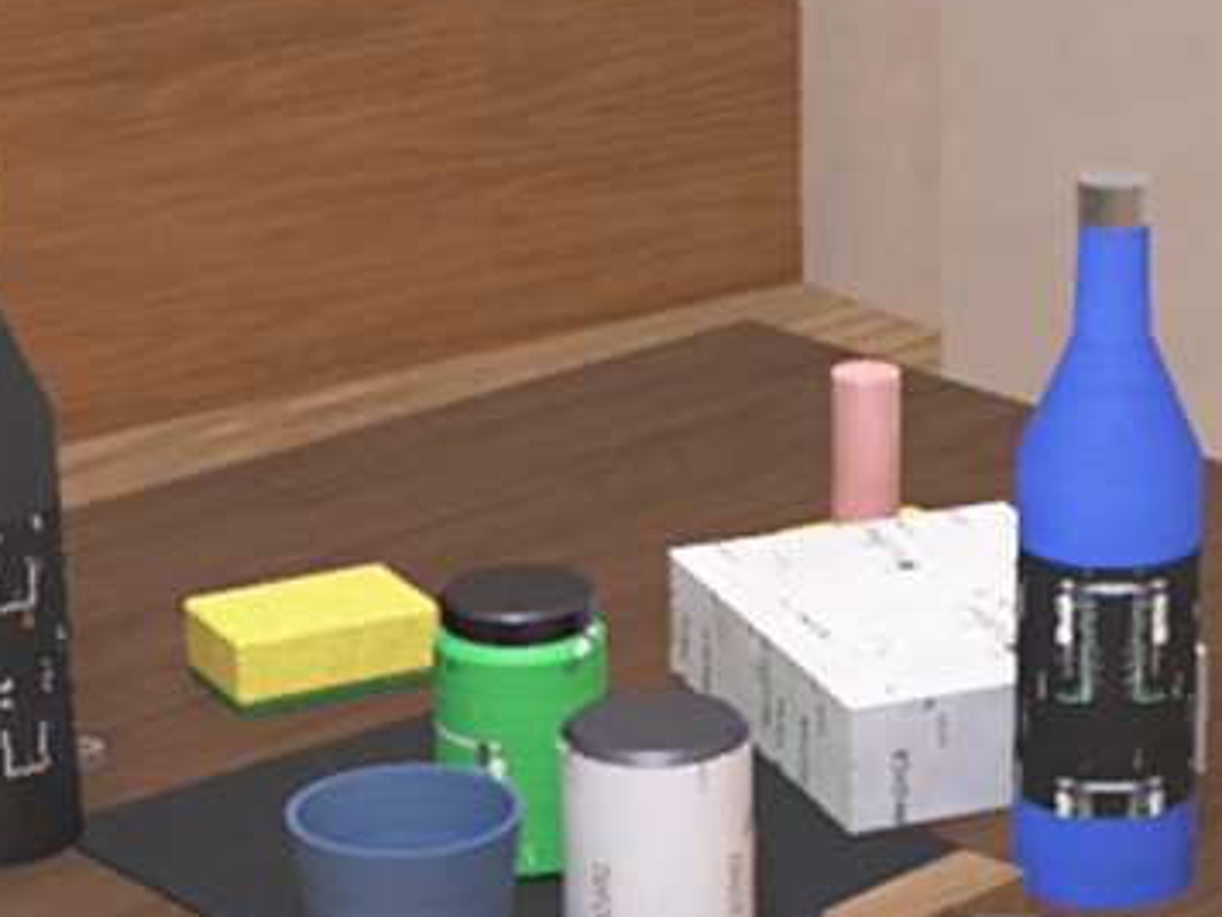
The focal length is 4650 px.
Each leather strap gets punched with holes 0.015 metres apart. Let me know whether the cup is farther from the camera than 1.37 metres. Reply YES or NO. YES
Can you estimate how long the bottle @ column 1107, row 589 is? About 0.31 metres.
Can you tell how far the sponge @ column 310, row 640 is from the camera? Roughly 2.1 metres.
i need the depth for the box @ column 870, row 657 Depth: 2.02 metres.
